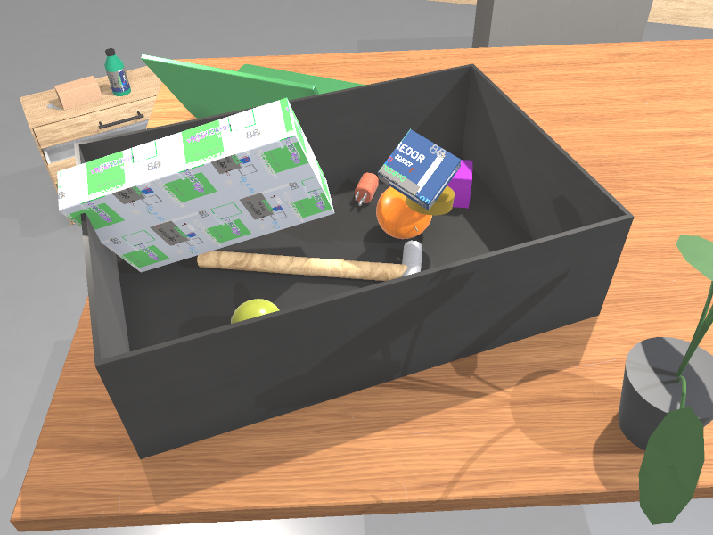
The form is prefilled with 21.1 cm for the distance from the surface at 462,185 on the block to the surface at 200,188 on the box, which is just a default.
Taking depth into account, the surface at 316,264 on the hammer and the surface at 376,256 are 9.6 cm apart.
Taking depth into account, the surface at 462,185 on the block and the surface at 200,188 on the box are 41.2 cm apart.
